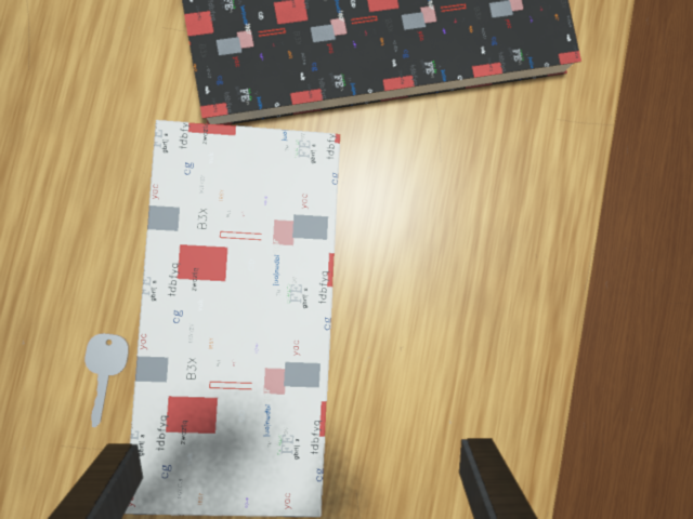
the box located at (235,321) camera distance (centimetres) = 26
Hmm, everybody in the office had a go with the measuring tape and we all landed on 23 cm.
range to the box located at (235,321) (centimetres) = 23
